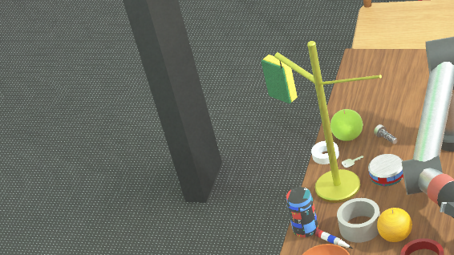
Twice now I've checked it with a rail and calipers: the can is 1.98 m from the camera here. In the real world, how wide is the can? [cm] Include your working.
Distance = 198.0 cm (given)
Opposite edges: (369, 170), (402, 170)
Size in pixels = 402 - 369 = 33 px
Focal length ~ 1160 px
Physical size = distance * size in pixels / focal length = 198.0 * 33 / 1160 = 5.6 cm
